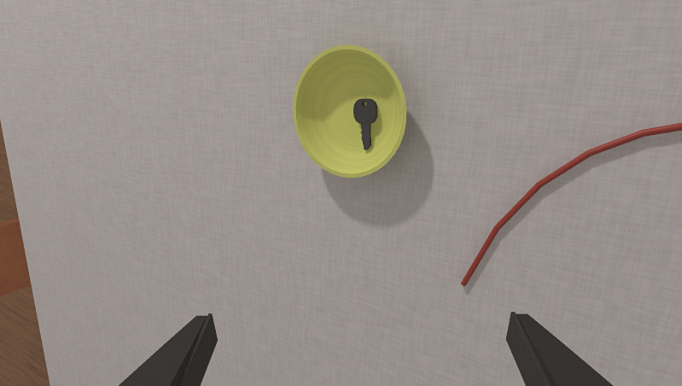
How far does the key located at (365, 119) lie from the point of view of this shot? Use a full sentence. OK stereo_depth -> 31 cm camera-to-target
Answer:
In camera coordinates, the key located at (365, 119) has a depth of 31 cm.
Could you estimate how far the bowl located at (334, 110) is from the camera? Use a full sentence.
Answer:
The distance between the lens and the bowl located at (334, 110) is 32.7 cm.
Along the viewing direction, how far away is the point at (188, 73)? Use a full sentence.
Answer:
Measured from the camera, the point at (188, 73) is 40.5 cm away.
